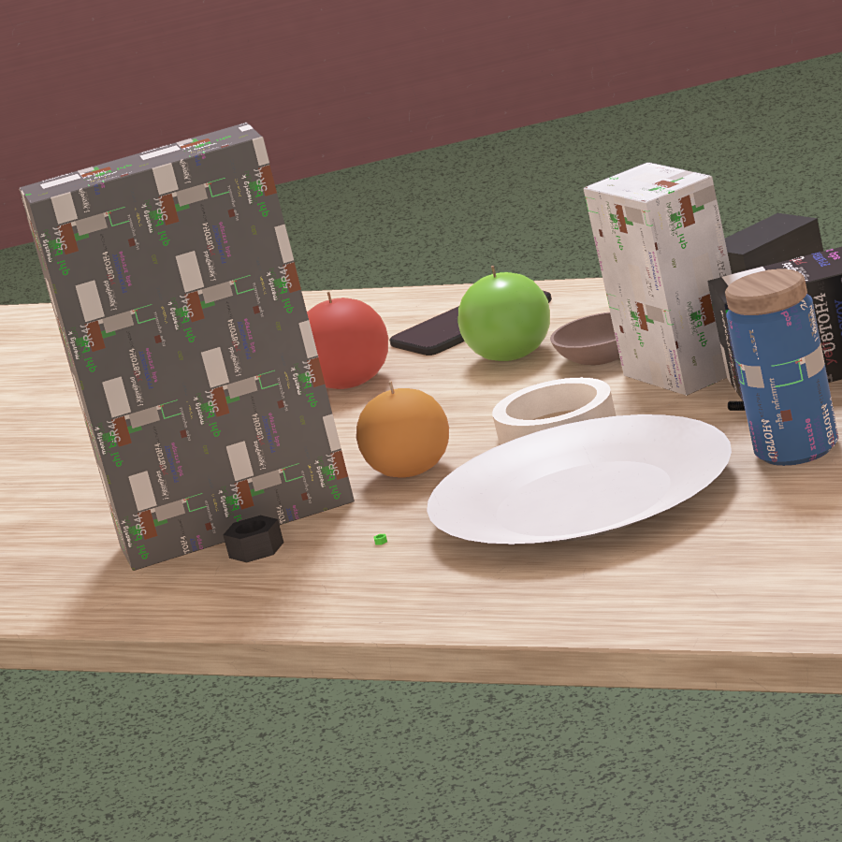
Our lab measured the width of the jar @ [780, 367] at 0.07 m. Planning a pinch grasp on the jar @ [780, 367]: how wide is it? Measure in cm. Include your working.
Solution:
Physical span ~ 7.0 cm (as stated)
Answer: 7.0 cm
